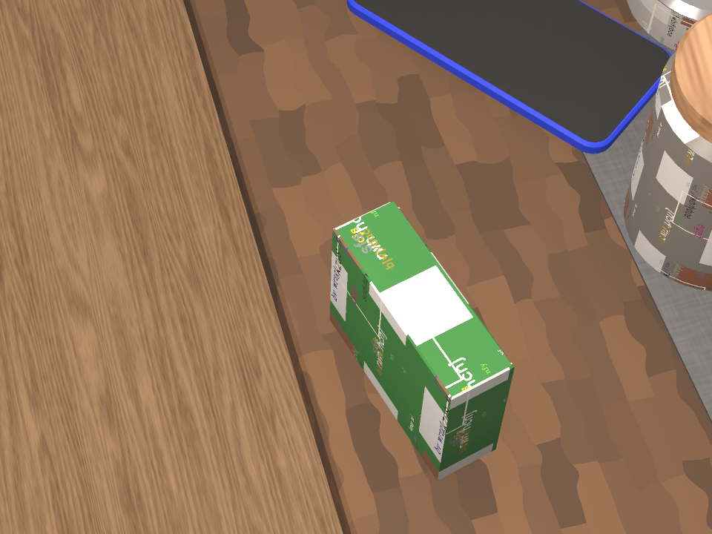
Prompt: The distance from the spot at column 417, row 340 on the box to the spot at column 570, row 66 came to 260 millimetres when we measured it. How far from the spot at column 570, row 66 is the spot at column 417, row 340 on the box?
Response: 260 millimetres.

